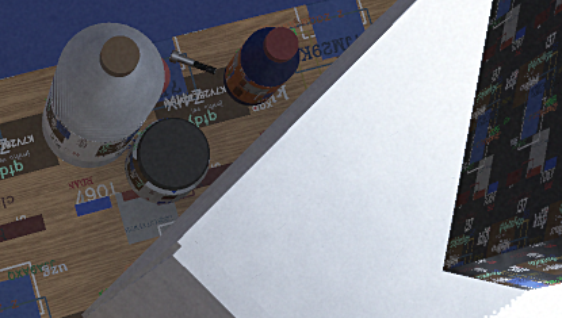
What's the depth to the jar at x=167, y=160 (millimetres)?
1475 mm.

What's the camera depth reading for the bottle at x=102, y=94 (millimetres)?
1298 mm.

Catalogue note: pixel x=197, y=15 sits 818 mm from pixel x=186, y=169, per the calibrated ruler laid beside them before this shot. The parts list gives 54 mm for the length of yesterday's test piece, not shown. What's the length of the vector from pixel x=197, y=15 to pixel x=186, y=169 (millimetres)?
818 mm.

